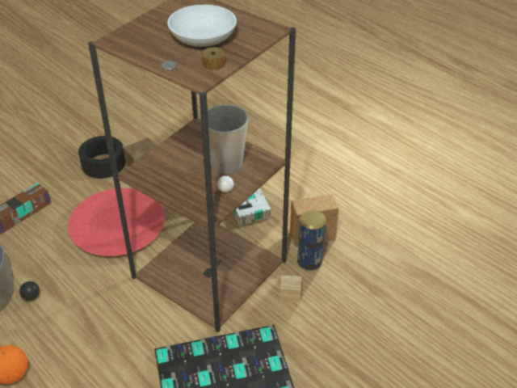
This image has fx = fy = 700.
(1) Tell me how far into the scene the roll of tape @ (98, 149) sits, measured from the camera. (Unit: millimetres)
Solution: about 1754 millimeters
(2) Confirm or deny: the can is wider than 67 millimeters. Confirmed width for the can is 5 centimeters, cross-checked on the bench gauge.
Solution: no
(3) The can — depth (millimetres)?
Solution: about 1441 millimeters
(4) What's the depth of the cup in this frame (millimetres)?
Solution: about 1246 millimeters
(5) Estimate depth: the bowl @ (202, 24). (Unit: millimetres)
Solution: about 1143 millimeters
